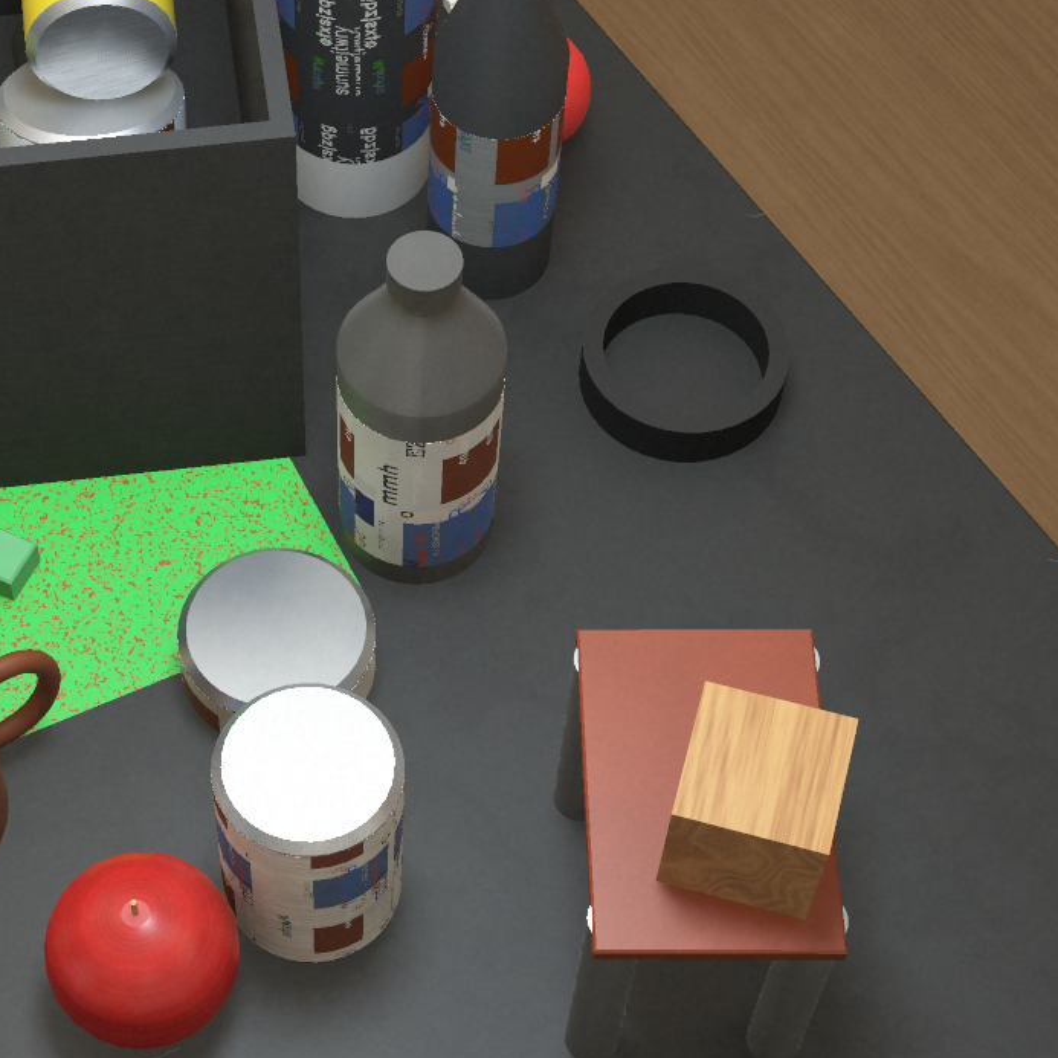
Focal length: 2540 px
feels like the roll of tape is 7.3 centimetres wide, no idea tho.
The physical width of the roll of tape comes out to 9.3 centimetres.
